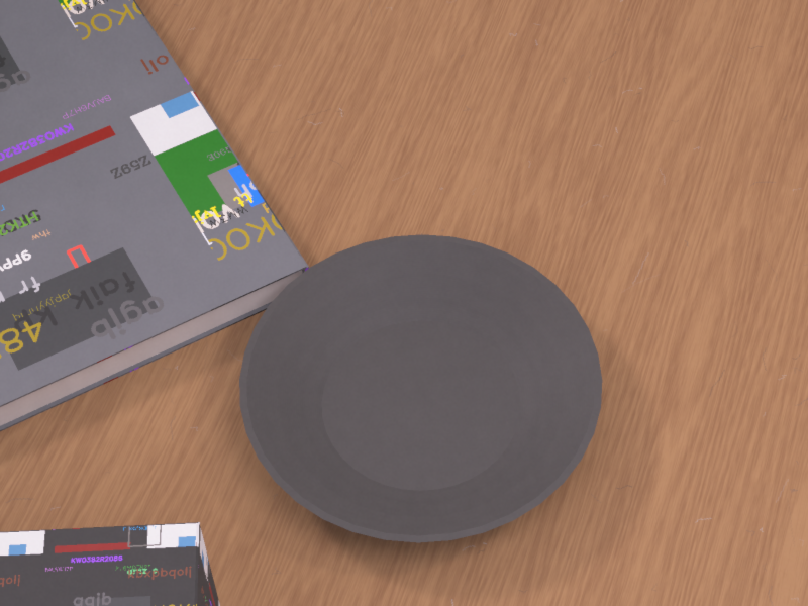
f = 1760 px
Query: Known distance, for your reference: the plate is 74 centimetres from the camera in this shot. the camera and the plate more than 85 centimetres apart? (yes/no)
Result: no
